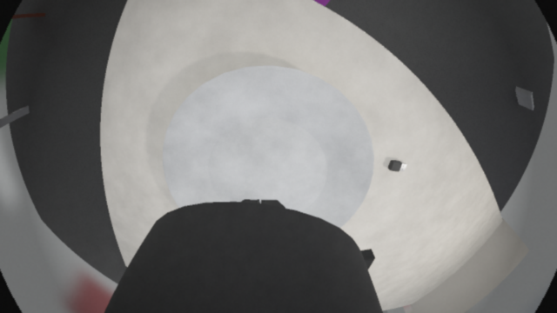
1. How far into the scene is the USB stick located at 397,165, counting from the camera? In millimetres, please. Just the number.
226
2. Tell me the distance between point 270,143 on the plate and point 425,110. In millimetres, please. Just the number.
222
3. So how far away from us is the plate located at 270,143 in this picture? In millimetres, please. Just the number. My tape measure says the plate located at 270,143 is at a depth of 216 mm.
216
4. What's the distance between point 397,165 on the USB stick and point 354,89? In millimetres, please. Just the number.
125
